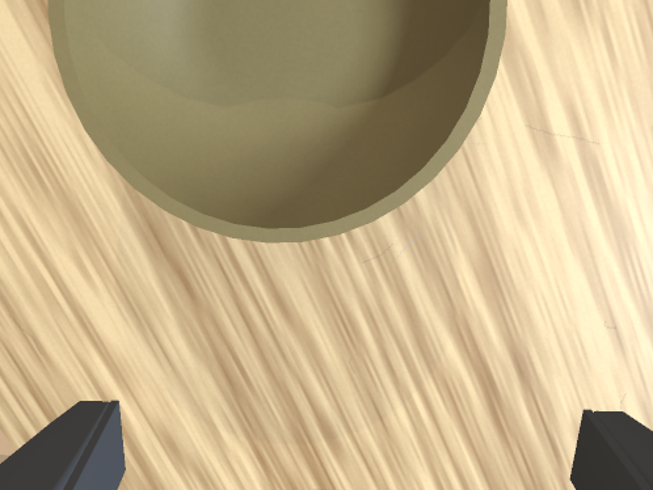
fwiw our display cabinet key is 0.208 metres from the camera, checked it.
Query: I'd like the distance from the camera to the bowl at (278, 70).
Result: Depth: 0.136 metres.
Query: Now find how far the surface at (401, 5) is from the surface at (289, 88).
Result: Roughly 0.029 metres in a straight line.
